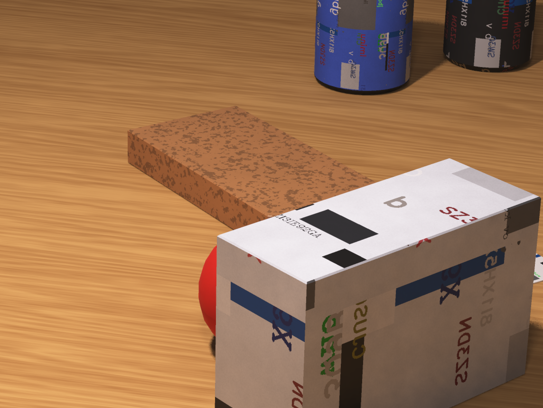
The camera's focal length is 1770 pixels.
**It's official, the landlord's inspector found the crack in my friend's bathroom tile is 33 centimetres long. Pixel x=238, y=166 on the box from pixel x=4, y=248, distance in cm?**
16.4 centimetres

